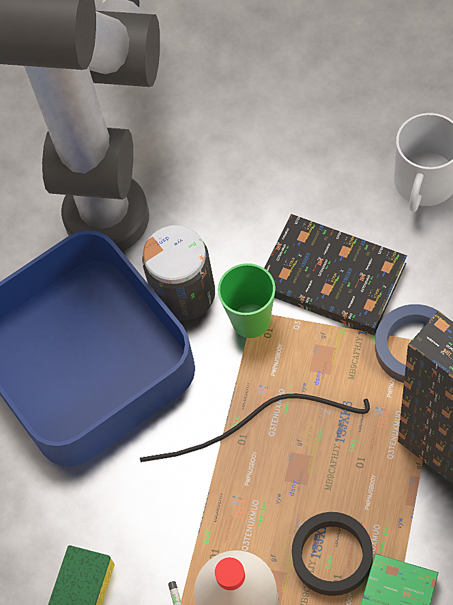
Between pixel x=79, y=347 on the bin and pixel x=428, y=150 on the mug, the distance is 57cm.
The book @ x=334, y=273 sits 178cm from the camera.
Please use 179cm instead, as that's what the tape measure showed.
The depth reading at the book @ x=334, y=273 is 179cm.
